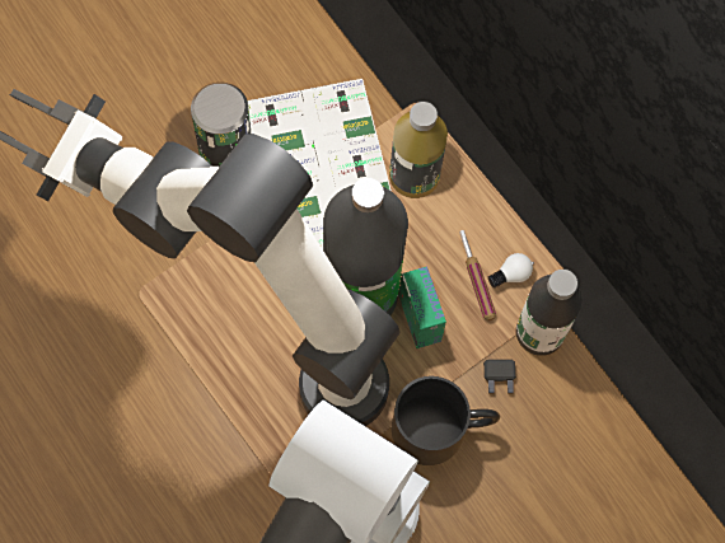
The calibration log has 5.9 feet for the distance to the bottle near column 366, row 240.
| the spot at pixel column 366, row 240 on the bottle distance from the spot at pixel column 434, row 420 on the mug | 1.2 feet. |
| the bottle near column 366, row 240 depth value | 5.9 feet. |
